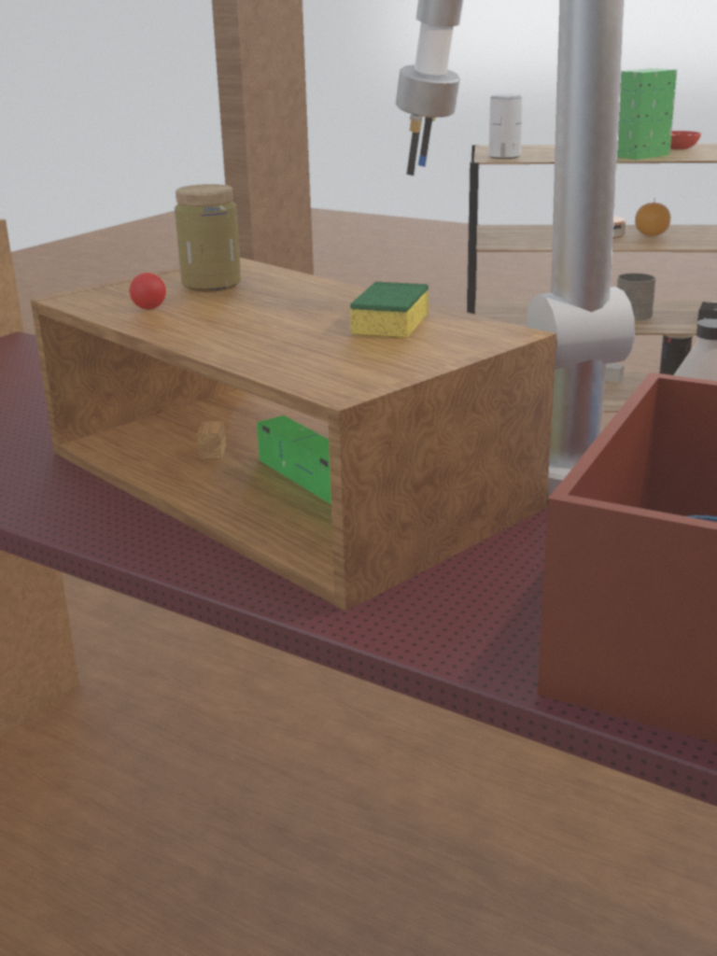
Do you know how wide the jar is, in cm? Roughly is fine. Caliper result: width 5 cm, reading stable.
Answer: 5
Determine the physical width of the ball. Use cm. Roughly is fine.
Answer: 3
